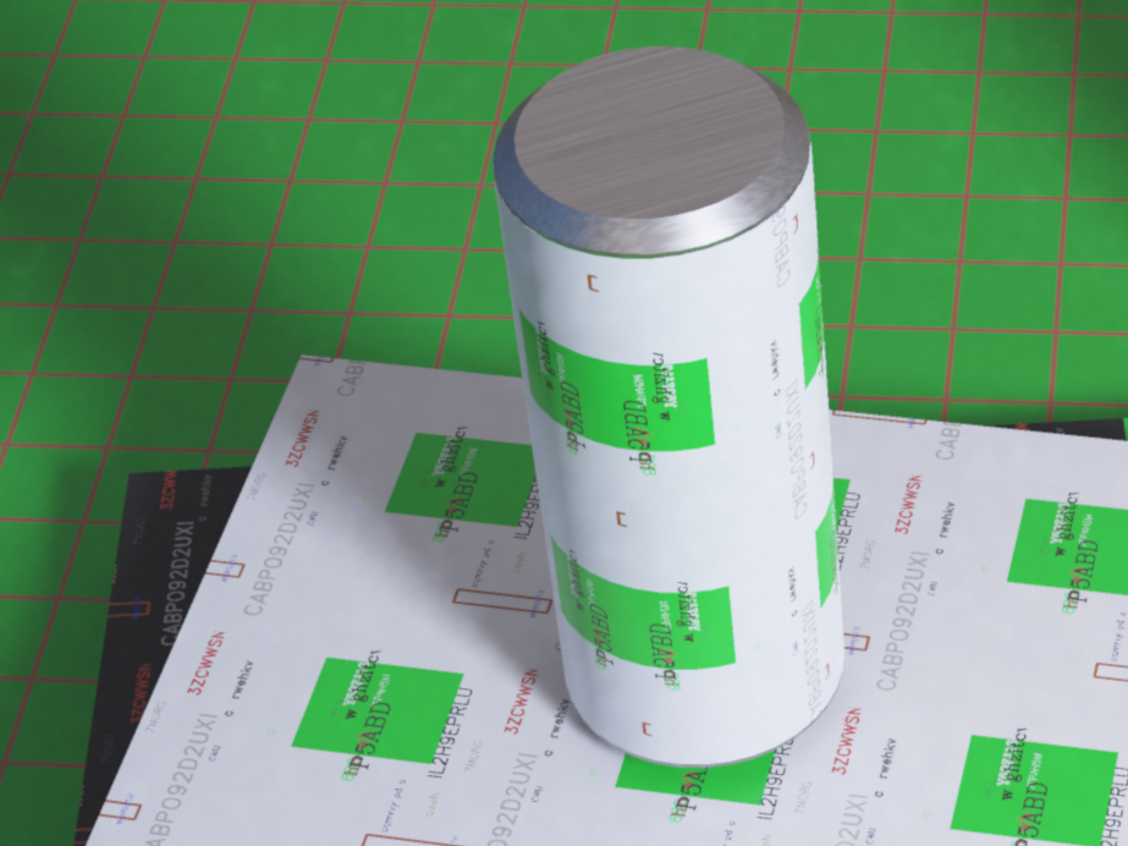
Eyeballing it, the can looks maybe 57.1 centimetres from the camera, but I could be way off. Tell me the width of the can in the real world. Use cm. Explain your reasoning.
Depth ≈ 64.9 cm
Endpoints: (529, 428), (827, 385)
Size in the image = sqrt((827 - 529)^2 + (428 - 385)^2) = 301 px
Focal length ≈ 3740 px
Actual size = depth * size in the image / focal length = 64.9 * 301 / 3740 = 5.2 cm
